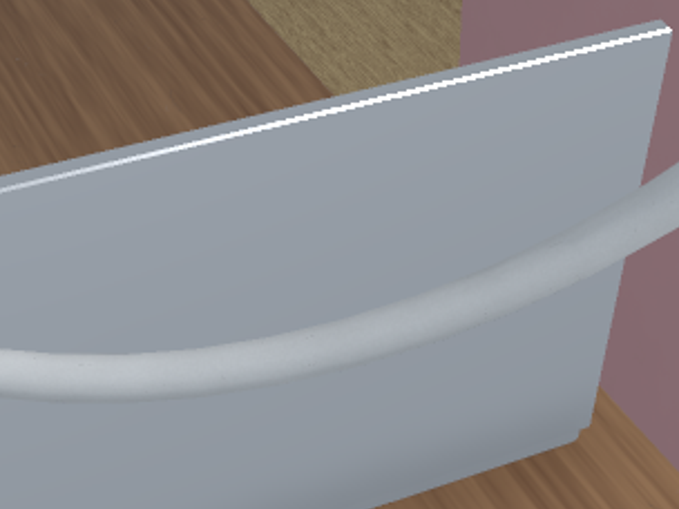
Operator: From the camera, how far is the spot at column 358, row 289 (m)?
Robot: approximately 0.678 metres
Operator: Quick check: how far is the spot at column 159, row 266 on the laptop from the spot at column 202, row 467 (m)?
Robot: approximately 0.112 metres
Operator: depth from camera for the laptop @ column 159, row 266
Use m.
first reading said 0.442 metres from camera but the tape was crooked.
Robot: approximately 0.625 metres
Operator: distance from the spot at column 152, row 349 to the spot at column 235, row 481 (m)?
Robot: approximately 0.092 metres
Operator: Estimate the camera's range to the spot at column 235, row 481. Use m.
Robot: approximately 0.718 metres
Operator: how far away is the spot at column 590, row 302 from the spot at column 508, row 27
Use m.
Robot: approximately 0.767 metres
